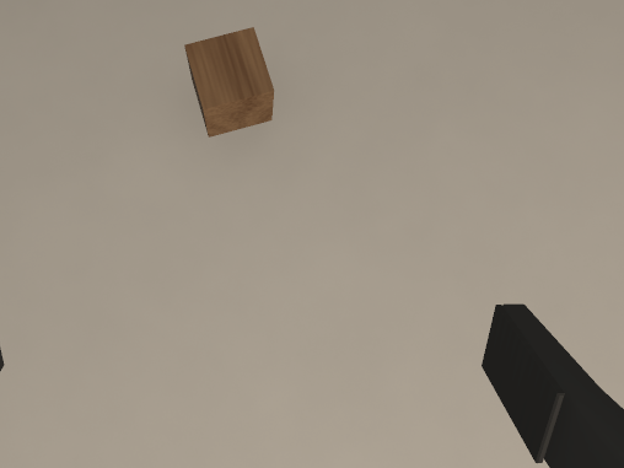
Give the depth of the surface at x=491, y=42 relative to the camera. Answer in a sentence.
Seen from the camera, the surface at x=491, y=42 lies at a depth of 33 centimeters.
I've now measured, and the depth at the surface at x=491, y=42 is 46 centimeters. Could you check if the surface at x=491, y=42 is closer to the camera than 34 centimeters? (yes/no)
no
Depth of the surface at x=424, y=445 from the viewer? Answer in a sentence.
Along the camera's viewing axis, the surface at x=424, y=445 is 39 centimeters out.
